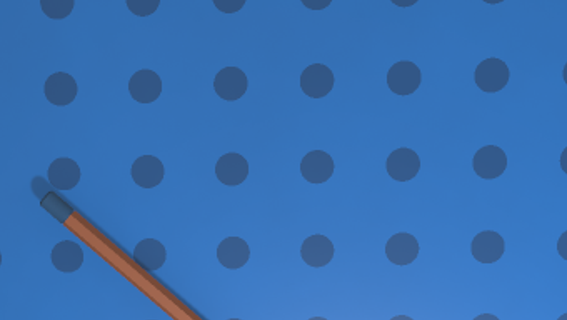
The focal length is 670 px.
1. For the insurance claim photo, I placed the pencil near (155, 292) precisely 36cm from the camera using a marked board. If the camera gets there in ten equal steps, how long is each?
3.6cm.
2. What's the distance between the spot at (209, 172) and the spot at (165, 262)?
Approx. 5.7cm.
